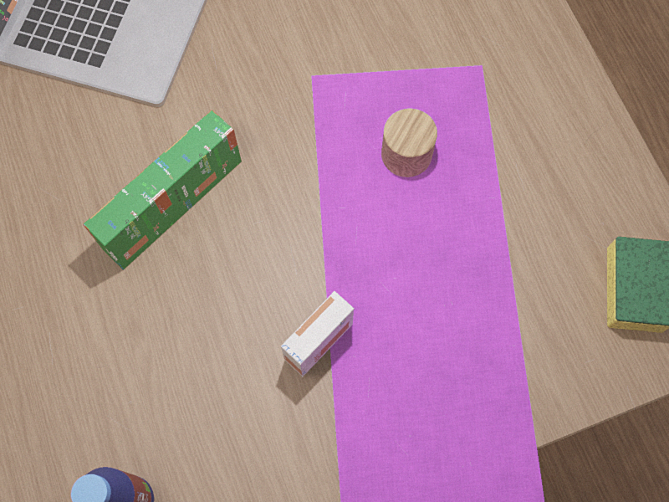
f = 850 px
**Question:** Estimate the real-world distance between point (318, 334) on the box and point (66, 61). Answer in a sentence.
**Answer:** Going straight from point (318, 334) on the box to point (66, 61) covers 18.1 inches.

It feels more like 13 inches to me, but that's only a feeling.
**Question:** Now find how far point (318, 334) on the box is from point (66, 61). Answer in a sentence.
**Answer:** A string stretched from point (318, 334) on the box to point (66, 61) would measure 18.1 inches.

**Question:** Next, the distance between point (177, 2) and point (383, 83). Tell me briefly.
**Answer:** Between point (177, 2) and point (383, 83), the distance is 10.6 inches.

